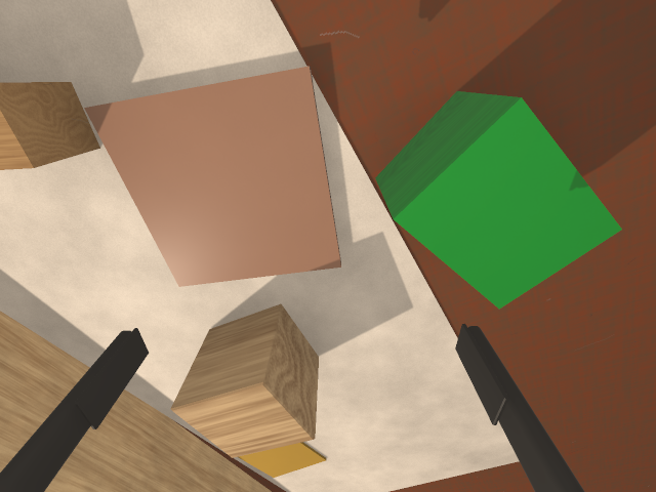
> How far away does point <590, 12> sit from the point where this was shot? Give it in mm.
120 mm
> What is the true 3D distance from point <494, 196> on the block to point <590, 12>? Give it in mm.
95 mm
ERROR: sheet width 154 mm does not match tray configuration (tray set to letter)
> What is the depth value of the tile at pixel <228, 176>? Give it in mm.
149 mm
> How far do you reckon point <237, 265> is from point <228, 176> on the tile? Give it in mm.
56 mm
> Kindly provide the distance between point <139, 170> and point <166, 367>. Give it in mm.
173 mm
